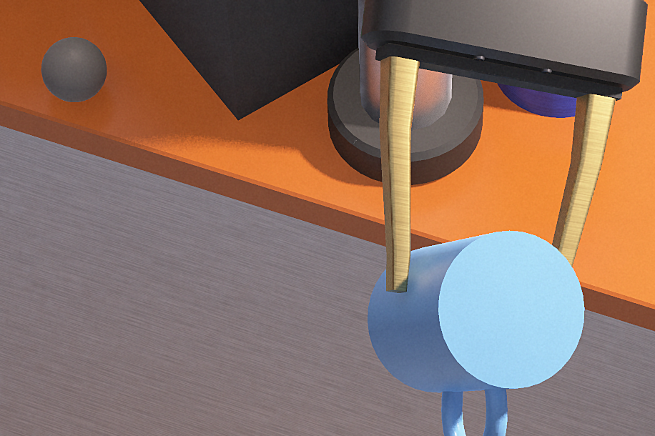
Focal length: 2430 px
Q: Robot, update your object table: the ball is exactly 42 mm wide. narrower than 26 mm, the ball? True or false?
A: false
